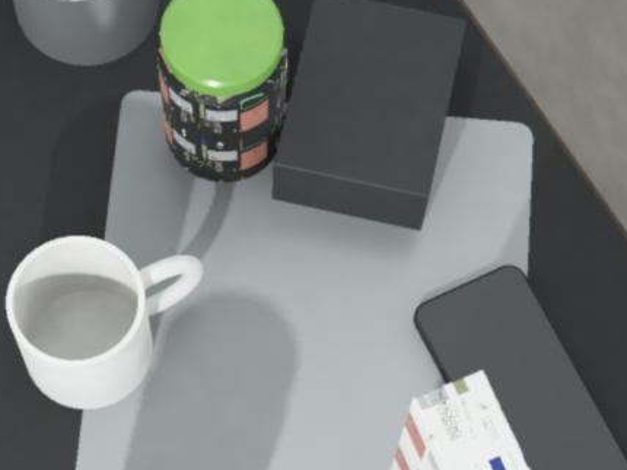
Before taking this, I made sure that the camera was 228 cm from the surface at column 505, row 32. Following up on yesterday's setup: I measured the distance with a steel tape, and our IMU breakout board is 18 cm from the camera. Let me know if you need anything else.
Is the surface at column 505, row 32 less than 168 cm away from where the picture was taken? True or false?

false

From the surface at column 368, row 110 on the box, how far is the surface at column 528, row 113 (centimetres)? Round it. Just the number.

14

